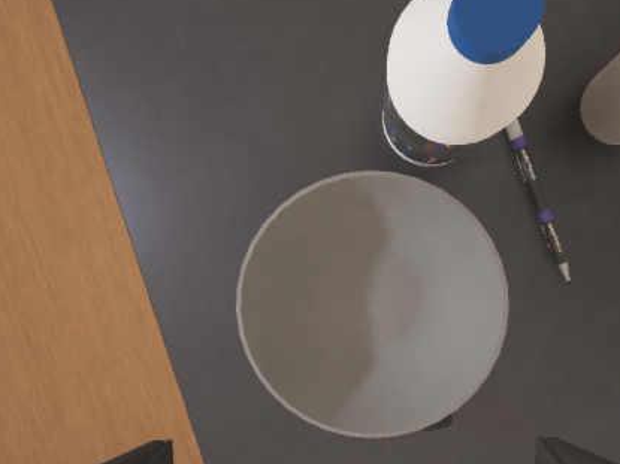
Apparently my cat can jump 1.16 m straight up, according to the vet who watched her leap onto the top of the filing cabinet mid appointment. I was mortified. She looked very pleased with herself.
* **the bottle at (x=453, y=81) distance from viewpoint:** 0.19 m
